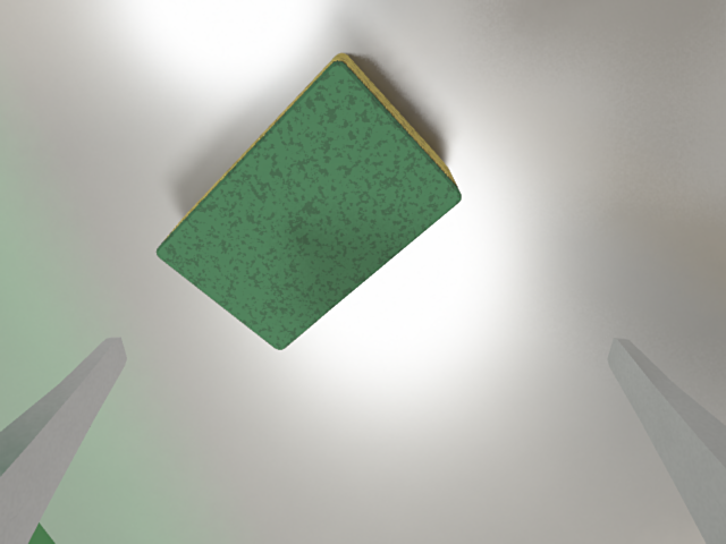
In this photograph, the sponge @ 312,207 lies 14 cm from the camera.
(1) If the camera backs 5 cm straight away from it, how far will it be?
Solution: 19 cm
